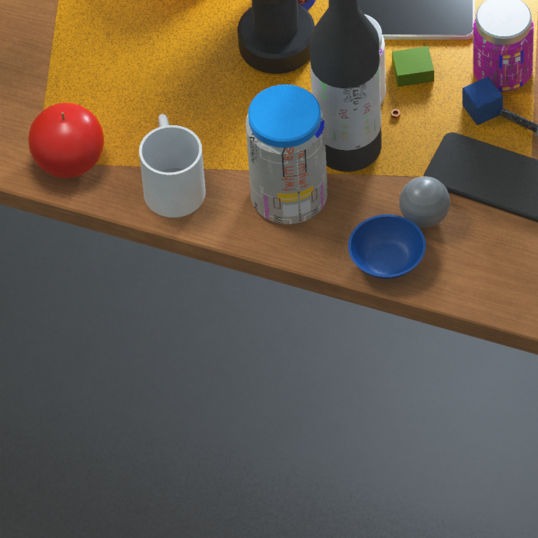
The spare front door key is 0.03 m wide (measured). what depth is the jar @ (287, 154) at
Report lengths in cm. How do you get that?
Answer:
Real span ≈ 8.4 cm
Edges: (248, 156), (325, 152)
Apparent span = √((325 − 248)² + (156 − 152)²) = 77 px
Focal length ≈ 3820 px
Depth = focal length × real span / apparent span = 3820 × 8.4 / 77 = 416.7 cm
